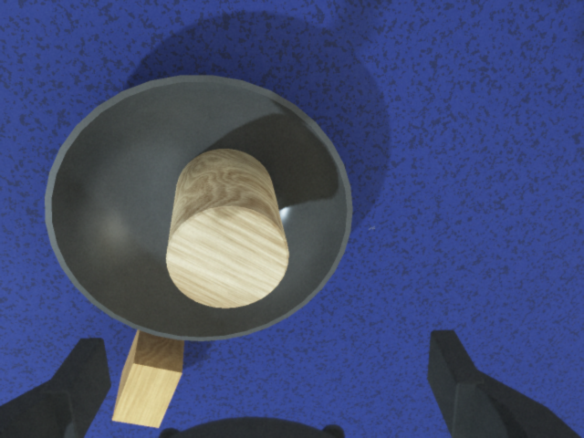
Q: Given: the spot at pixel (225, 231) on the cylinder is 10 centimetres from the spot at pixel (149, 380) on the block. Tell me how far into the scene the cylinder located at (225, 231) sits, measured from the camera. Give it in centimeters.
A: 16.2
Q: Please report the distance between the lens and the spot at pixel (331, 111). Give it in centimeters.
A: 20.6
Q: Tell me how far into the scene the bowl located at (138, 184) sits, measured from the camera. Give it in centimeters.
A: 20.6
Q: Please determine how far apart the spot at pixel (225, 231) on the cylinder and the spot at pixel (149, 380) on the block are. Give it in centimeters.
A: 10
